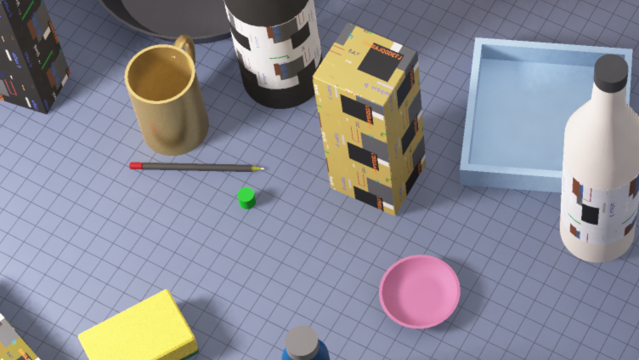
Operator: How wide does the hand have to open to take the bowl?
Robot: about 0.3 feet
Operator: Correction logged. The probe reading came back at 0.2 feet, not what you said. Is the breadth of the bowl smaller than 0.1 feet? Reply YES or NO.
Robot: NO
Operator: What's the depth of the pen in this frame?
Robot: about 4.7 feet
